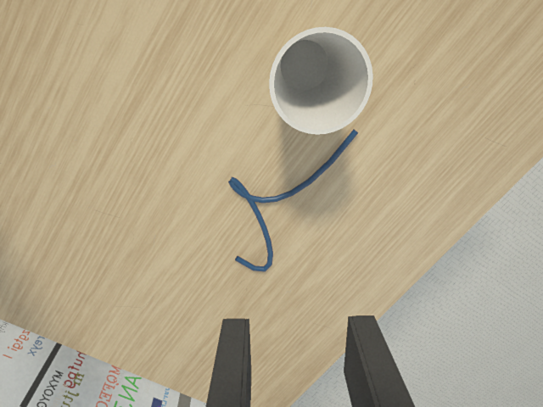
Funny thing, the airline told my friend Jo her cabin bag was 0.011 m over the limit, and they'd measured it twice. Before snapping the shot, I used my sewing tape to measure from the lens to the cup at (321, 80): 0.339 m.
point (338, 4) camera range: 0.318 m.
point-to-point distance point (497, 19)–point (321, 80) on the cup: 0.152 m.
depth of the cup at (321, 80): 0.339 m.
